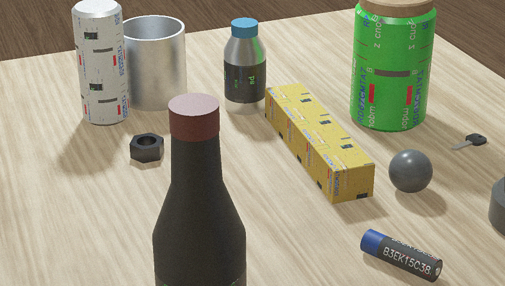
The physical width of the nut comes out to 35 mm.
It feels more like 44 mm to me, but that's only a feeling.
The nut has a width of 35 mm.
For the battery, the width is 20 mm.
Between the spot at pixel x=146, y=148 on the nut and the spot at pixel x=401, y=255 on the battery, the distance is 299 mm.
